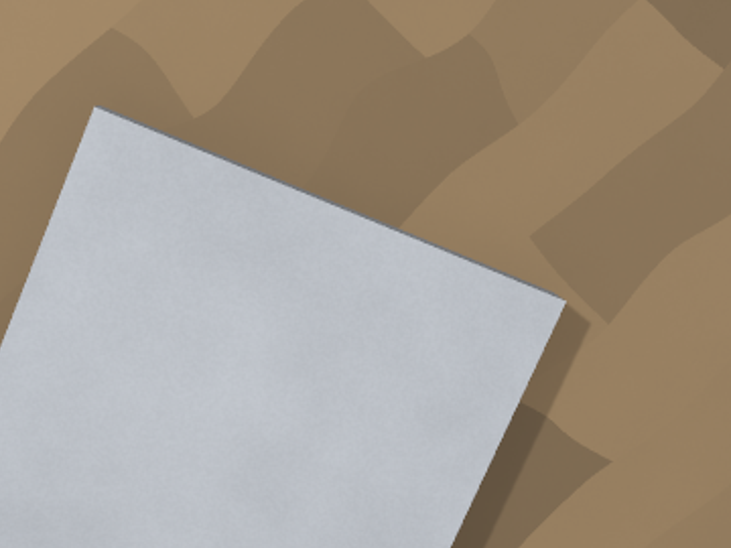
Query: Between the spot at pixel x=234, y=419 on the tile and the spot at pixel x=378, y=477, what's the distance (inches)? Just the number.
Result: 1.3
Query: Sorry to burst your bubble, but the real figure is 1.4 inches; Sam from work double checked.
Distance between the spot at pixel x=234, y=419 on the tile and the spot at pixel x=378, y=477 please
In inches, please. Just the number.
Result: 1.4
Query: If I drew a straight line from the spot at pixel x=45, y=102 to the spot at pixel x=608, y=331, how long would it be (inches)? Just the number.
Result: 5.5
